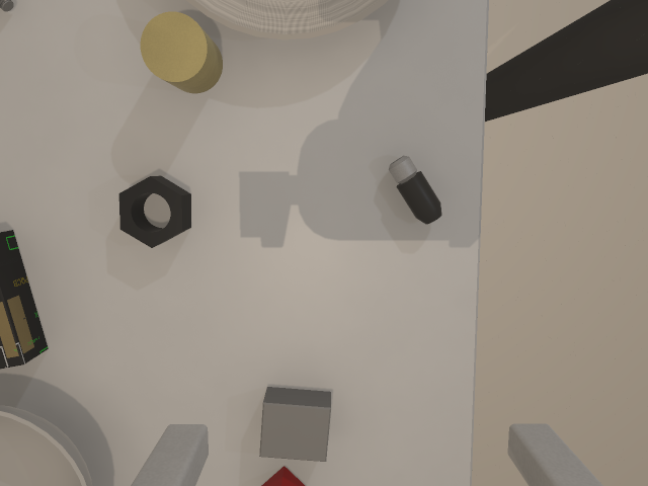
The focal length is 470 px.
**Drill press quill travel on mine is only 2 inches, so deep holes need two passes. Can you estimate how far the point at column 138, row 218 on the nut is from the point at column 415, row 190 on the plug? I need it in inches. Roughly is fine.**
Roughly 7 inches.

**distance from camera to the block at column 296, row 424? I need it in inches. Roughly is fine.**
Roughly 12 inches.

